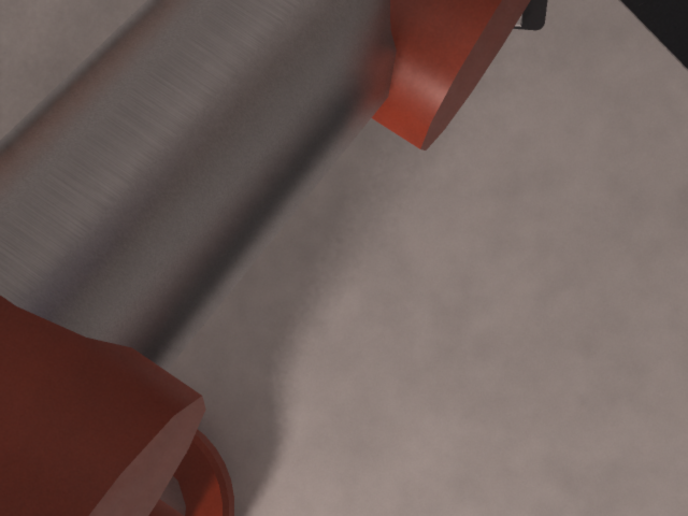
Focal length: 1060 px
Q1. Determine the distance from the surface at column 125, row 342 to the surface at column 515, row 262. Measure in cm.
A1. 52.2

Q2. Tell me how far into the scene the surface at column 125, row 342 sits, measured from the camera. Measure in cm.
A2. 28.6

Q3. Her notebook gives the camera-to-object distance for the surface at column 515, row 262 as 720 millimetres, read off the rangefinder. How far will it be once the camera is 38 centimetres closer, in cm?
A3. 34

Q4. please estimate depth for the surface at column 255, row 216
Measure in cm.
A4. 29.4

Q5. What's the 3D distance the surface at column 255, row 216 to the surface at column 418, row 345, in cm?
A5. 43.4

